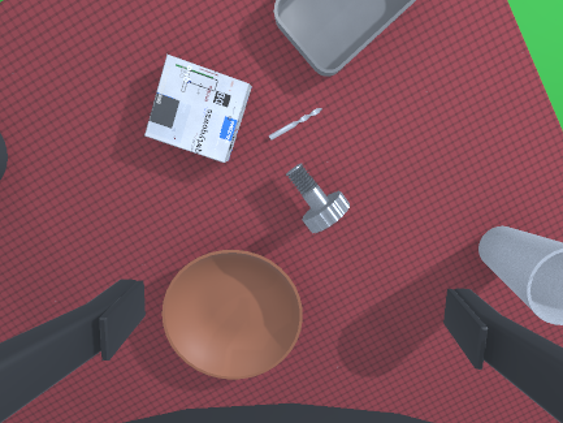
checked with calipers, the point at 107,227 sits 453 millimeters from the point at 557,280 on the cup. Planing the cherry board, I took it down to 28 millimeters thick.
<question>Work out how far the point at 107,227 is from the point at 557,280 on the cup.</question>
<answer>453 millimeters</answer>
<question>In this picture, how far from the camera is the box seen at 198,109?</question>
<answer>About 344 millimeters</answer>
